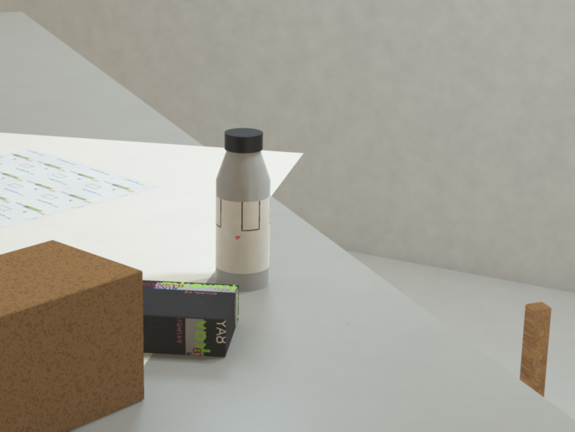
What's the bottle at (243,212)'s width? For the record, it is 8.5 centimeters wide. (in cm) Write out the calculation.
Actual size = 8.5 cm (given)
Answer: 8.5 cm
